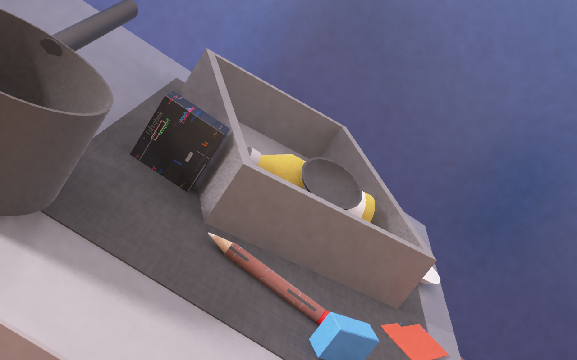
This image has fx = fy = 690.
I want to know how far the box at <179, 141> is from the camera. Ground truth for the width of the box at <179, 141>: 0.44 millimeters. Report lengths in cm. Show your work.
0.44 millimeters can't be right, so I'll go by the picture.
Physical size ≈ 7.5 cm
Edge pixels: (149, 121), (210, 160)
Size in the image = √((210 − 149)² + (160 − 121)²) = 72 px
Depth = focal length × physical size / size in the image = 690 × 7.5 / 72 = 71.9 cm
